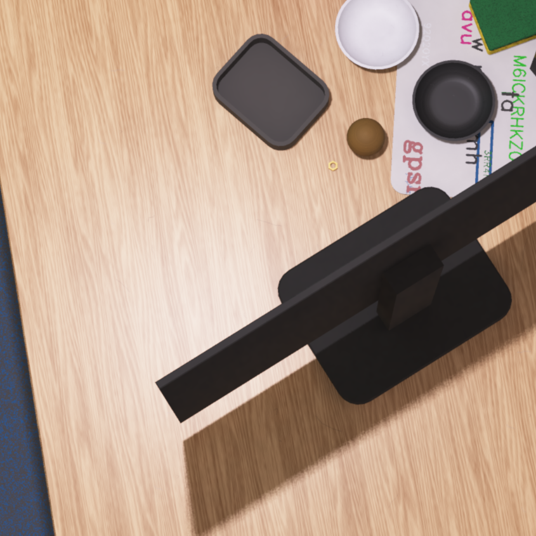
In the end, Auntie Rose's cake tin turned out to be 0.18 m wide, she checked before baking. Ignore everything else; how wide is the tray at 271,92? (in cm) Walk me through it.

Distance from the camera ≈ 259.6 cm
Endpoints: (231, 57), (310, 126)
Apparent span = √((310 - 231)² + (126 - 57)²) = 105 px
Focal length ≈ 2340 px
Actual span = distance from the camera × apparent span / focal length = 259.6 × 105 / 2340 = 11.6 cm
